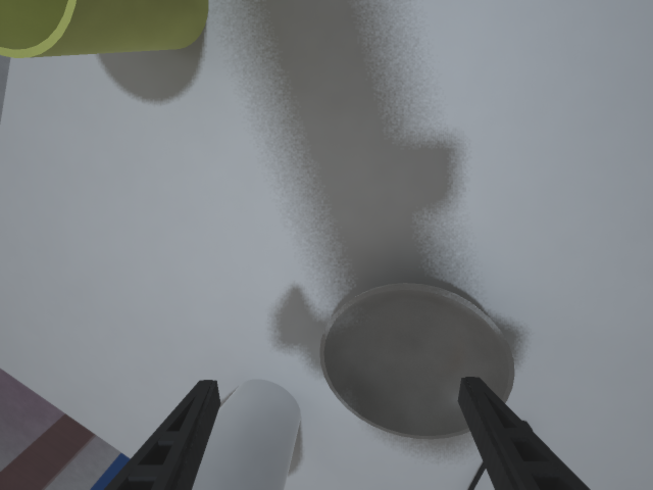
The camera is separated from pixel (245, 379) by 32.4 centimeters.
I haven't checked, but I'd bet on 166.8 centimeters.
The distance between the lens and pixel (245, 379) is 32.4 centimeters.
